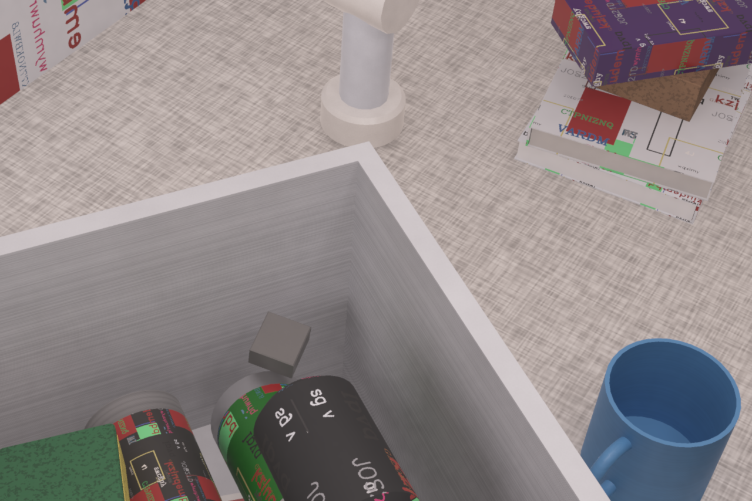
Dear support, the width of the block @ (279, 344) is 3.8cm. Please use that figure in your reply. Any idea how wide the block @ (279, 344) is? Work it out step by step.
True span ~ 3.8 cm (your figure)
So the width is 3.8 cm.
